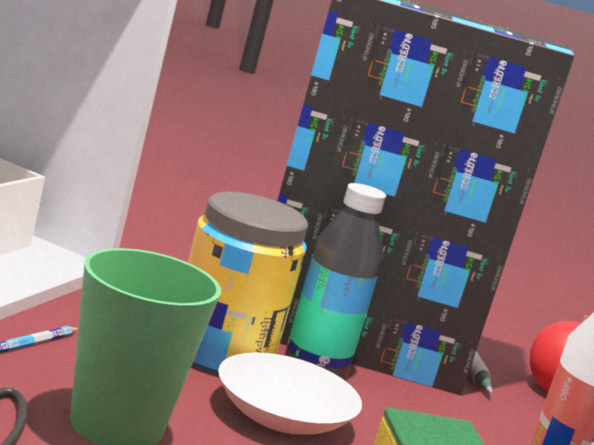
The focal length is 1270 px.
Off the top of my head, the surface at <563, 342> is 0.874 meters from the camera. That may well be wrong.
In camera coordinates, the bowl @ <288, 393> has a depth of 0.946 meters.
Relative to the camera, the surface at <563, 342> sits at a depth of 1.071 meters.
